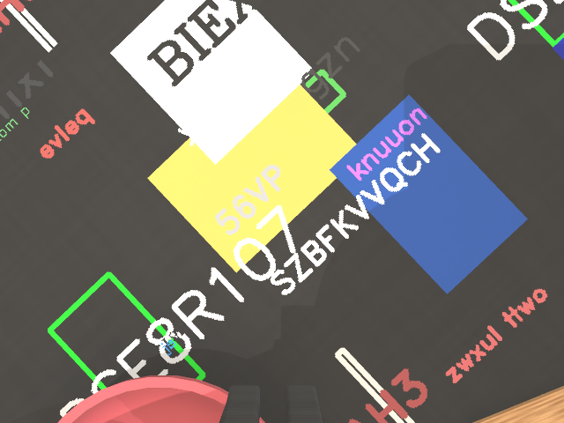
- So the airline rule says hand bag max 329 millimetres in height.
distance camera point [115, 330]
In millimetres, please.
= 168
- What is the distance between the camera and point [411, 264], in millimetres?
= 165
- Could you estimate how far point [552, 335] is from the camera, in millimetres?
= 164
